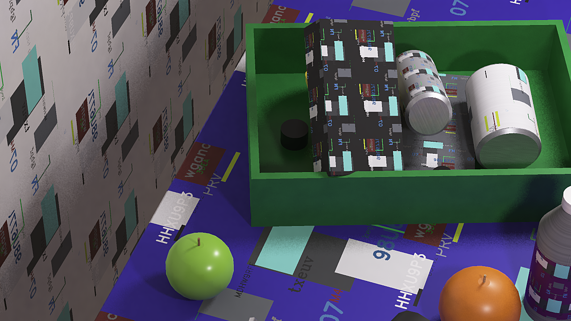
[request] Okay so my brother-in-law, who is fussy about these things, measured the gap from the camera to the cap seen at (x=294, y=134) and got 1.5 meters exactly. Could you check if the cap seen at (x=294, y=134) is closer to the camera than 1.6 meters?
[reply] Yes.
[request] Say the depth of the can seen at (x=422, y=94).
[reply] 1.43 meters.
